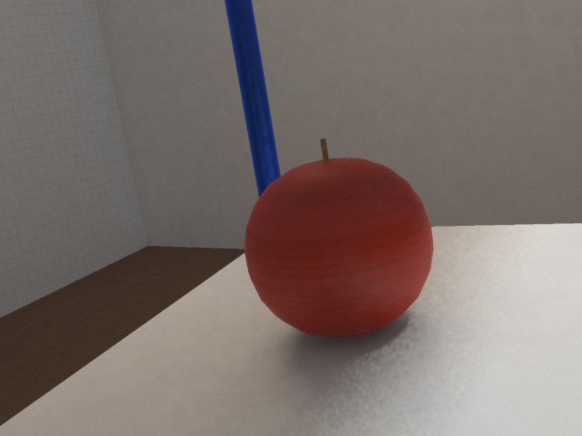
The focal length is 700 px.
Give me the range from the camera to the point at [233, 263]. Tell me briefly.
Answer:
Depth: 44.1 cm.
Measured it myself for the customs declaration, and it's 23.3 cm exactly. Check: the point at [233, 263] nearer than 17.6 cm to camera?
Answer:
No.
